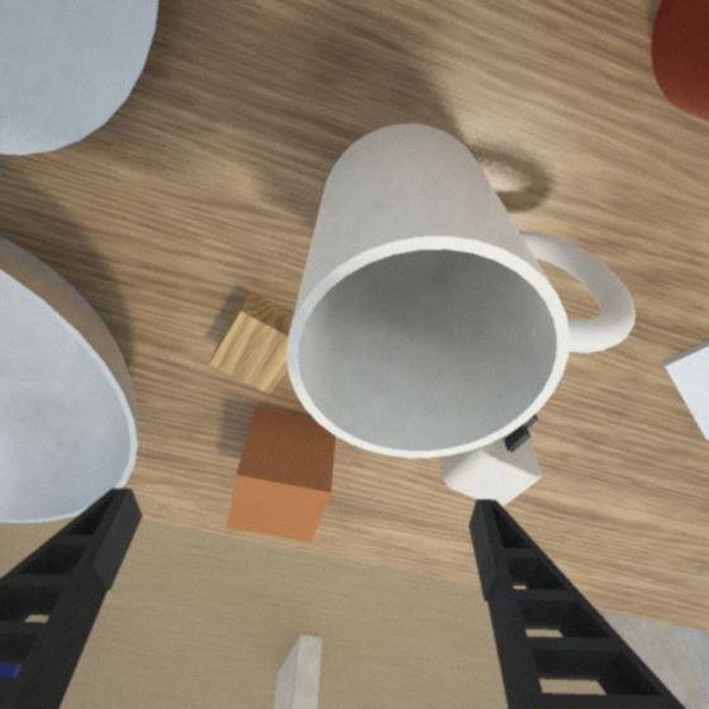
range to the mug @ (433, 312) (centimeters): 20.8
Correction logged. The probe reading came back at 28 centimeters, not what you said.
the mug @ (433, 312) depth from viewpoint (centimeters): 28
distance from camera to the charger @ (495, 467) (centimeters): 34.2
